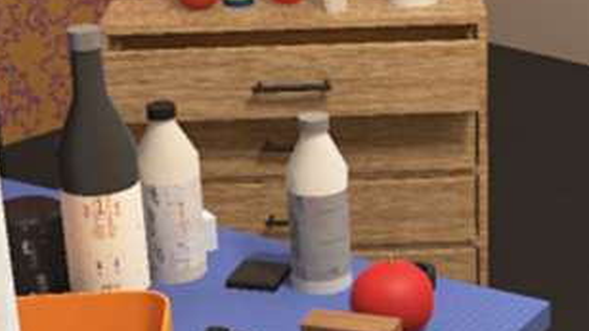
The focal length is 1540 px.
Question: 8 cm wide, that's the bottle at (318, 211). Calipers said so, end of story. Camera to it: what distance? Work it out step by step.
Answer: Physical size: about 8.0 cm, as given
Edge pixels: (287, 204), (346, 201)
Size in pixels = sqrt((346 - 287)^2 + (204 - 201)^2) = 59 px
Depth = focal length * physical size / size in pixels = 1540 * 8.0 / 59 = 208.8 cm
